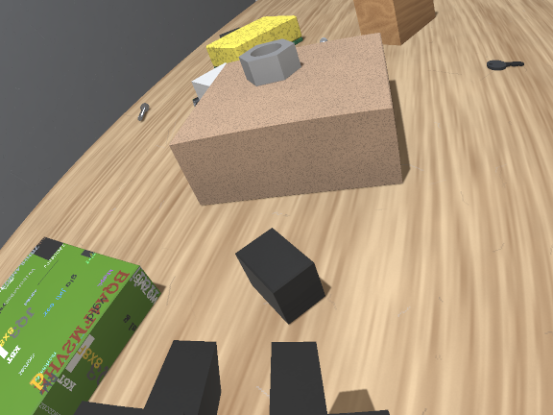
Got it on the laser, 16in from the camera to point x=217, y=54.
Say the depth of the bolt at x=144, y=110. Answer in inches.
15.4in.

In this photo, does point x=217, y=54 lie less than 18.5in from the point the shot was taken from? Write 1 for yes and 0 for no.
1

